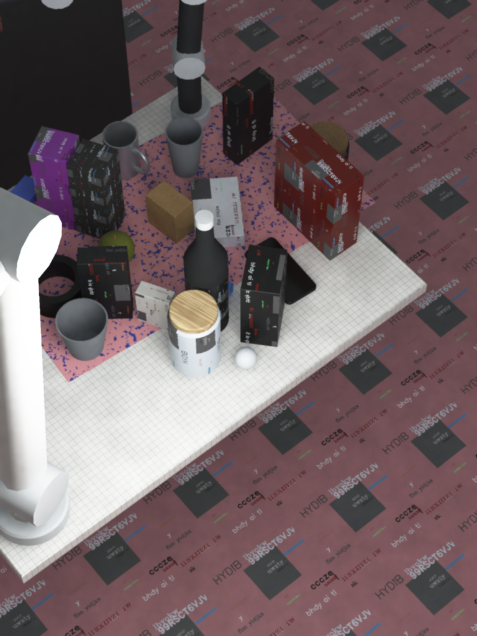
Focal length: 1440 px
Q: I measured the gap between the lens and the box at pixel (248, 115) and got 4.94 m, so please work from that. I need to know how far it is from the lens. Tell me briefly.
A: Based on your figure, 4.94 m.
